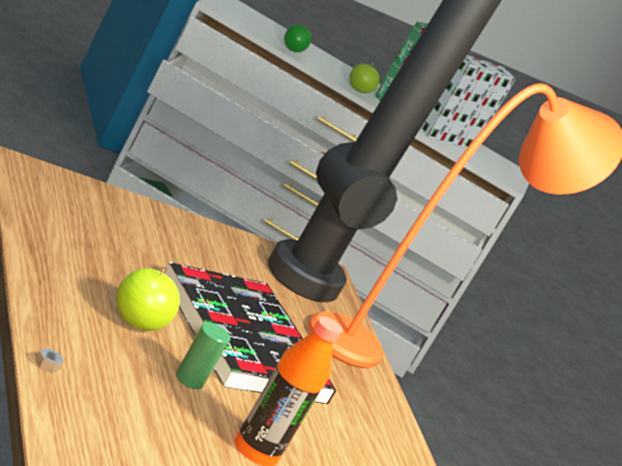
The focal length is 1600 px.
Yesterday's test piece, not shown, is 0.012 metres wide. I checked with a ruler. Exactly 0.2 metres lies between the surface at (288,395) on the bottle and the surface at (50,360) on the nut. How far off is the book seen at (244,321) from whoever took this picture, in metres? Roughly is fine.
1.5 metres
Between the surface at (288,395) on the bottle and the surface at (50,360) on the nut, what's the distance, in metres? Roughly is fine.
0.2 metres
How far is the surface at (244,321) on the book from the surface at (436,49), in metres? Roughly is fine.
0.3 metres
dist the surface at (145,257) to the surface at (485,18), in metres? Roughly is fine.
0.4 metres
